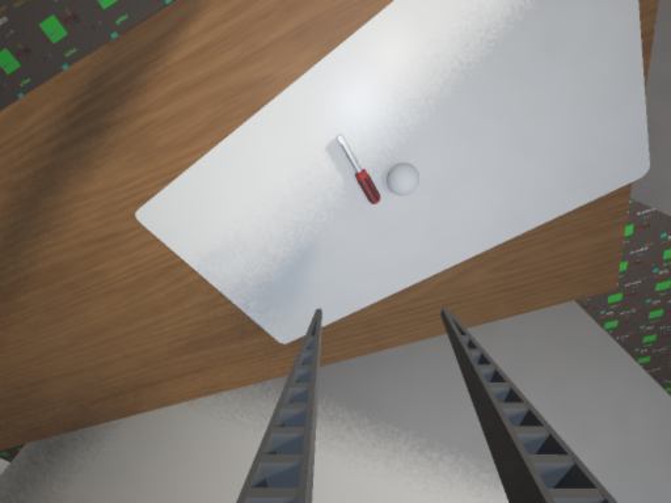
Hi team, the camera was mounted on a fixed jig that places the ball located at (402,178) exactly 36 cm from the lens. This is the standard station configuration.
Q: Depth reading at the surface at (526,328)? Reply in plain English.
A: Depth: 68.4 cm.
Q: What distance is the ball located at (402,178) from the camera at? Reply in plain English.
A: 36 cm.
